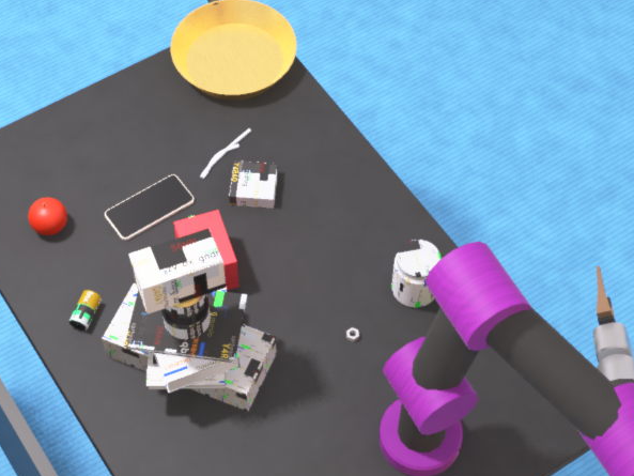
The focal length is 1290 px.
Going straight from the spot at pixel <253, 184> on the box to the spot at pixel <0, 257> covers 0.46 m.
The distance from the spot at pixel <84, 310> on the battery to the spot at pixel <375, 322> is 0.49 m.
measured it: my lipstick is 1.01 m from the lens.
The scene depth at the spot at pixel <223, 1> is 2.52 m.
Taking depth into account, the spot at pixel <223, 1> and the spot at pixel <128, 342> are 0.8 m apart.
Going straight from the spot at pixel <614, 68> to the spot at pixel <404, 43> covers 0.59 m.
